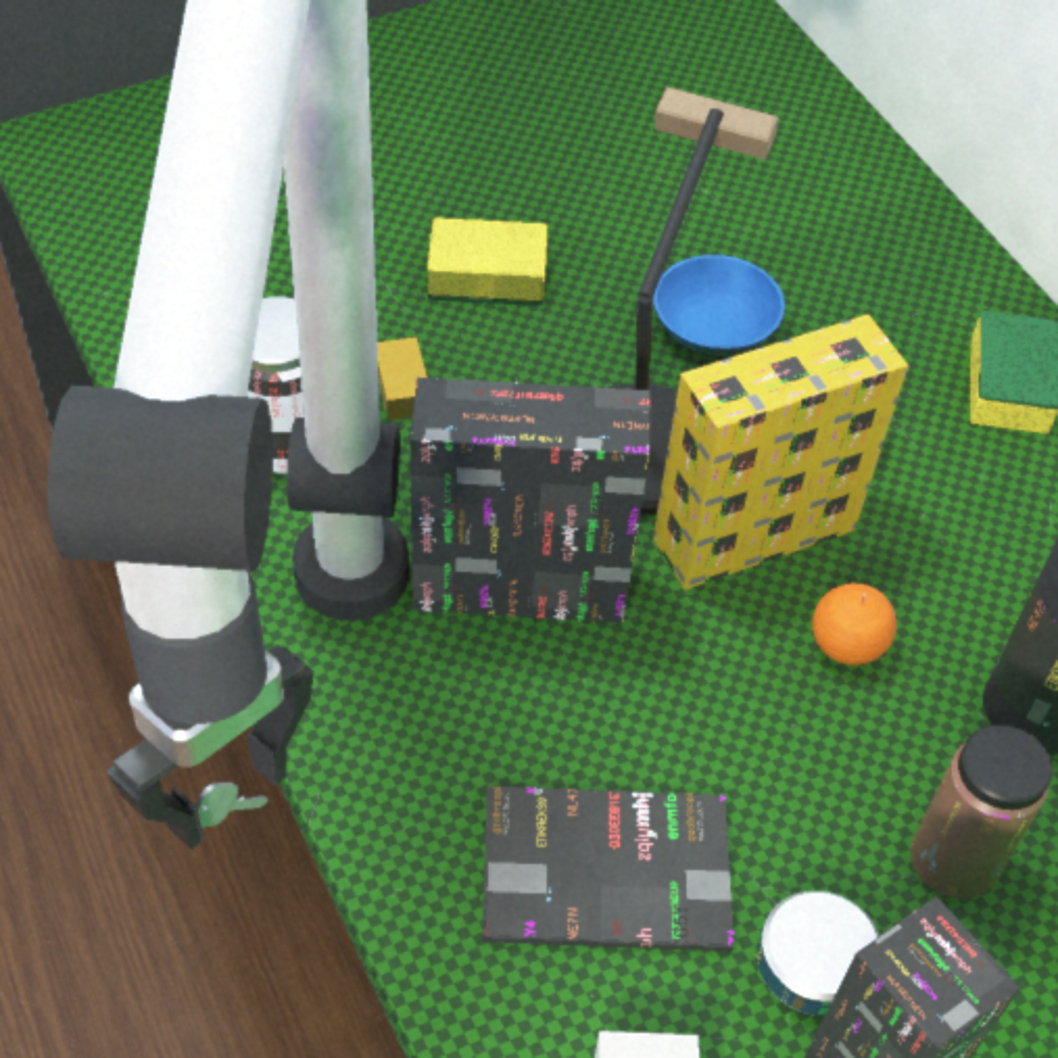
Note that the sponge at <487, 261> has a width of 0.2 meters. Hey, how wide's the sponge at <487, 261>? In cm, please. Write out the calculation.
Actual size = 20.0 cm (from the question)
So the width is 20.0 cm.
